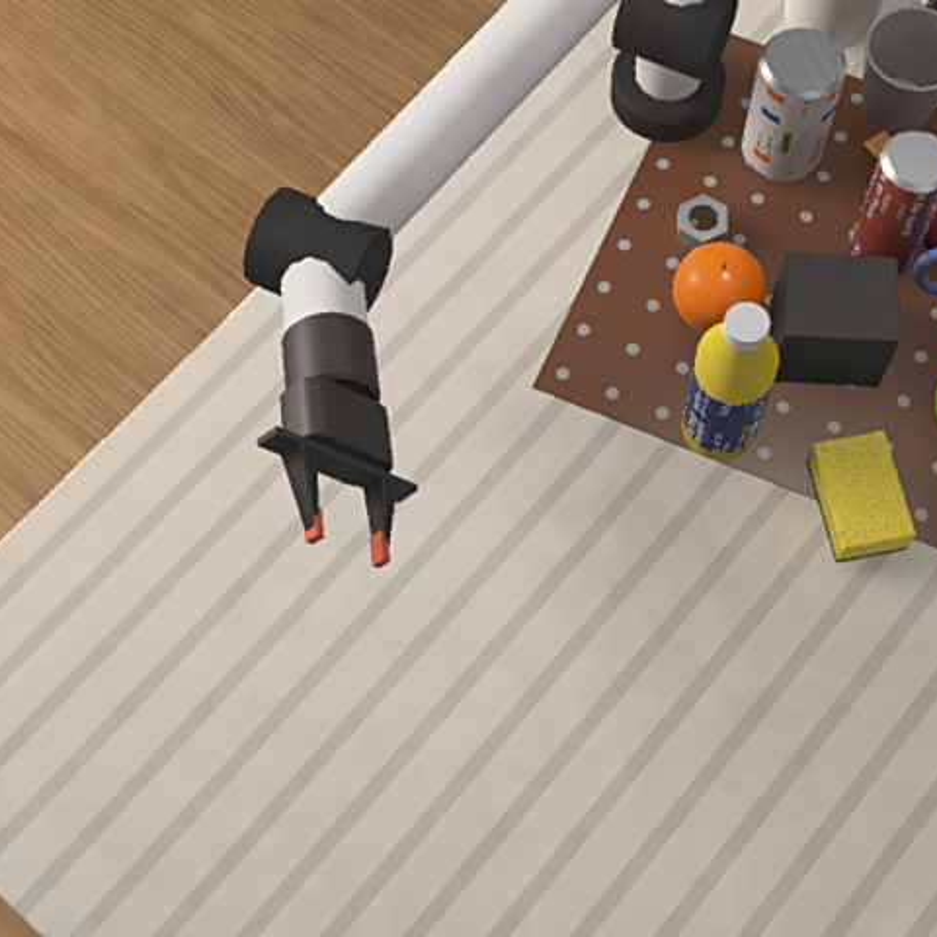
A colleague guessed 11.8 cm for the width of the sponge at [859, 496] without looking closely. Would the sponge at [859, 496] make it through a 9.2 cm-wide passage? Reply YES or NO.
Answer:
YES
